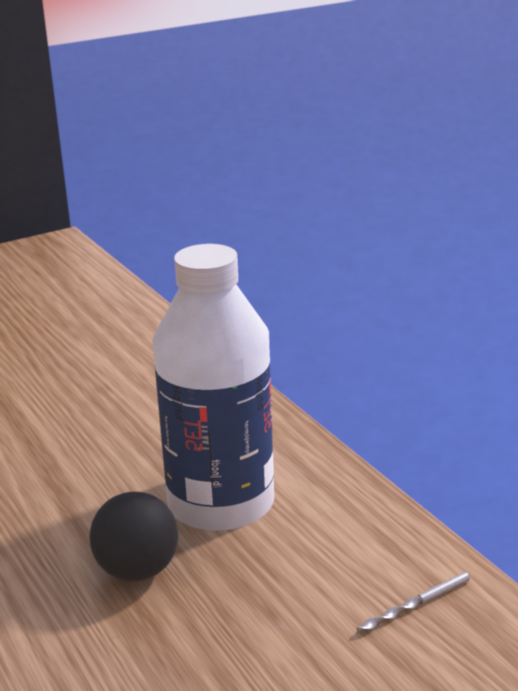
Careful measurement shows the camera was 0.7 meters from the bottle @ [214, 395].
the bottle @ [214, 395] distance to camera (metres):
0.7
